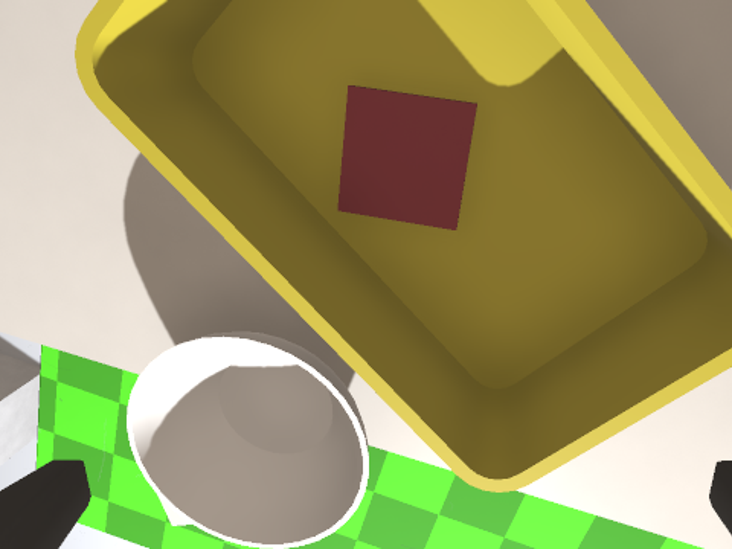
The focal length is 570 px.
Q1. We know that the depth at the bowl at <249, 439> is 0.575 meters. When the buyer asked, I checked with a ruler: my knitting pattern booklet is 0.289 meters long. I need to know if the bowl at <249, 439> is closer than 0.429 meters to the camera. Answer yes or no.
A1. no

